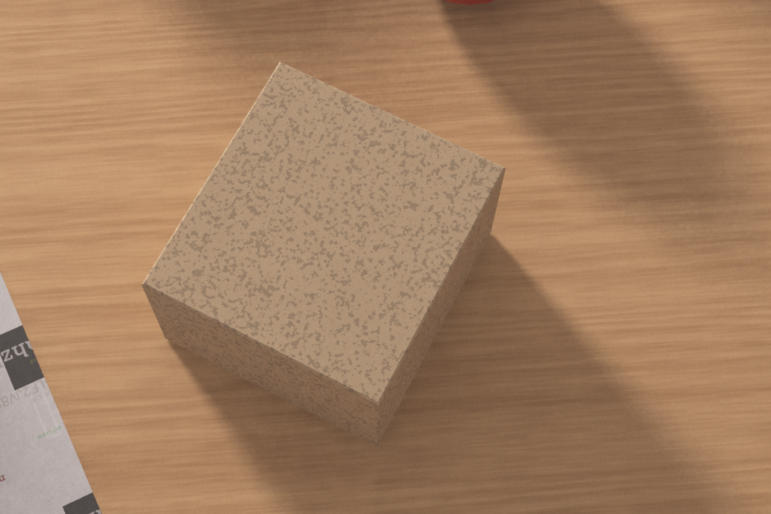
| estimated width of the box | 11.3 cm. |
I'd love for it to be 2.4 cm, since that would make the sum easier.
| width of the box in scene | 11.3 cm. |
